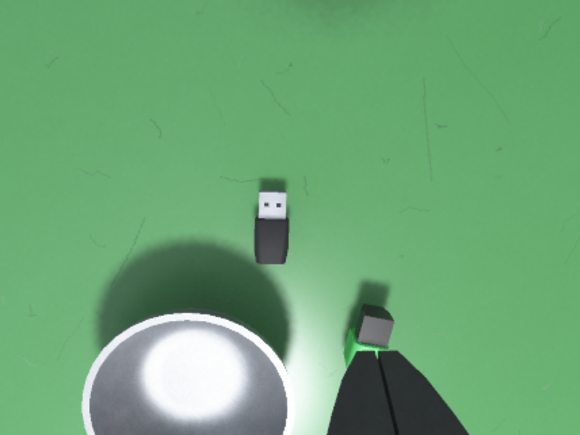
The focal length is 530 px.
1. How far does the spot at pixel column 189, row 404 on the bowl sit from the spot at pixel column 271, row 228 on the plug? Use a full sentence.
The straight-line distance between the spot at pixel column 271, row 228 on the plug and the spot at pixel column 189, row 404 on the bowl is 9.6 centimetres.
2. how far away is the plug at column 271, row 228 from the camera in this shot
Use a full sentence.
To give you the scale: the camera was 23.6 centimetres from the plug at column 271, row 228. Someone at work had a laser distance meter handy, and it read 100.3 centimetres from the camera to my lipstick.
The plug at column 271, row 228 has a depth from the camera of 23.6 centimetres.
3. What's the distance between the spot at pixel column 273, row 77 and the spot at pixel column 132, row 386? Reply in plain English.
Straight-line distance, the spot at pixel column 273, row 77 to the spot at pixel column 132, row 386: 15.7 centimetres.
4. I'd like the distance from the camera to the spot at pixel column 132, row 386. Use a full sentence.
Relative to the camera, the spot at pixel column 132, row 386 sits at a depth of 25.2 centimetres.
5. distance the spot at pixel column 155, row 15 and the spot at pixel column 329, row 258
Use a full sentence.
The 3D distance between the spot at pixel column 155, row 15 and the spot at pixel column 329, row 258 comes to 13 centimetres.
